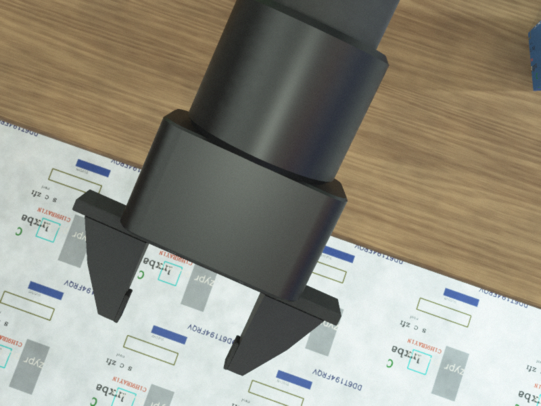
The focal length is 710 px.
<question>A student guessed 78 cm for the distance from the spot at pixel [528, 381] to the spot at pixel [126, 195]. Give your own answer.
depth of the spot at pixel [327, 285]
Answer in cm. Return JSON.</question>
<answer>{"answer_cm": 150.8}</answer>
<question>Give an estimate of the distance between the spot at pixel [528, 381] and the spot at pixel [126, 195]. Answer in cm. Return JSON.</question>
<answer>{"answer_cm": 94.2}</answer>
